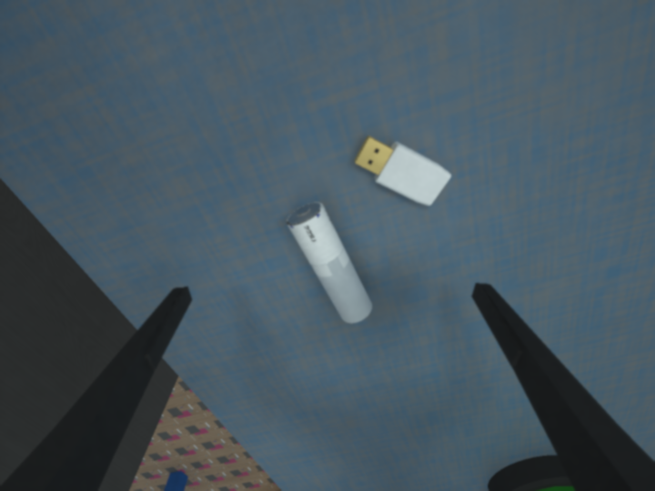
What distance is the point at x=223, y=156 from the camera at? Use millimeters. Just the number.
138

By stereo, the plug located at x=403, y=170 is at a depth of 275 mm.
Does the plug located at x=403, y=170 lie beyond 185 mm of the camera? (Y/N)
Y.

